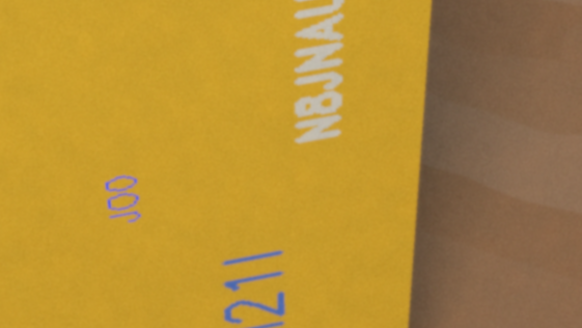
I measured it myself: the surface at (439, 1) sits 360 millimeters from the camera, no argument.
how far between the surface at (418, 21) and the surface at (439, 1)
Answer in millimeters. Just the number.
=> 135
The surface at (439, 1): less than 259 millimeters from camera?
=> no
